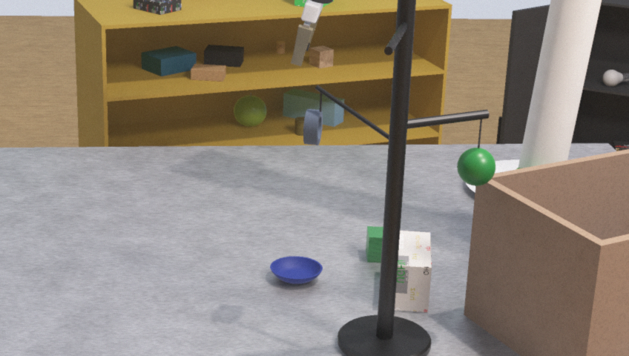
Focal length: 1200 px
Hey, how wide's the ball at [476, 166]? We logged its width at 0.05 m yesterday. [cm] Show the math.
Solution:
Physical size ~ 5.0 cm (your figure)
Answer: 5.0 cm
